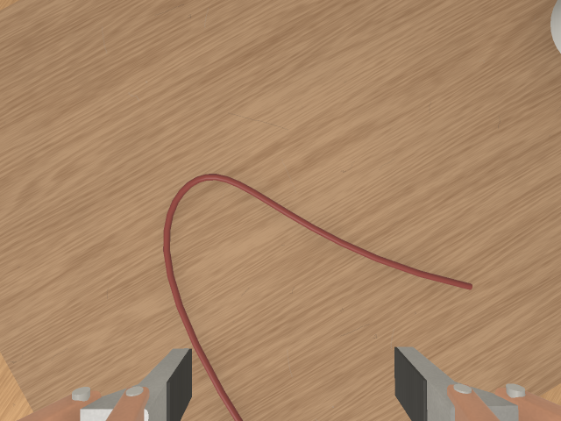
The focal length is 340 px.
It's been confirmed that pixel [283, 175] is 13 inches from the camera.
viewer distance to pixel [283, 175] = 13 inches
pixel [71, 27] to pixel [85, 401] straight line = 14 inches
